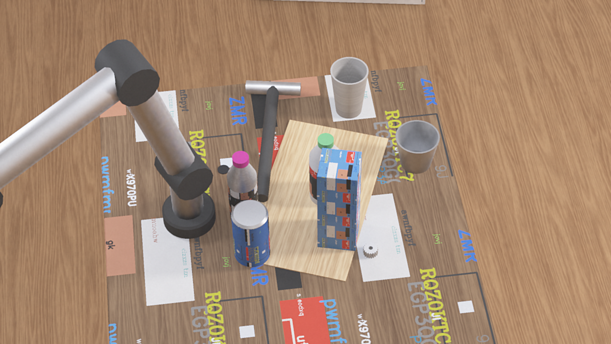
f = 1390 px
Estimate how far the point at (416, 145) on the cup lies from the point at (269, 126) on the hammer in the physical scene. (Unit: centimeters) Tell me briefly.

~29cm

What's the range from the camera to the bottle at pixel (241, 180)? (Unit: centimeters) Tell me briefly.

Roughly 249cm.

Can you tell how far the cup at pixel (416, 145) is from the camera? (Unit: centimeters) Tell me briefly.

That's 270cm.

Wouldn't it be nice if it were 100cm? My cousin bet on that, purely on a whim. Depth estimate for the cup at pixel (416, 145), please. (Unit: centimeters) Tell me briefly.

About 270cm from the camera.

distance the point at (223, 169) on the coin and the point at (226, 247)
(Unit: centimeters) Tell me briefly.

They're about 19cm apart.

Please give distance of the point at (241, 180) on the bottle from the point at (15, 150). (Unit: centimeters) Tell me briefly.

Around 49cm.

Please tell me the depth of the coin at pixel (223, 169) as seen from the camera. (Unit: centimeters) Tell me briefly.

Its depth is about 268cm.

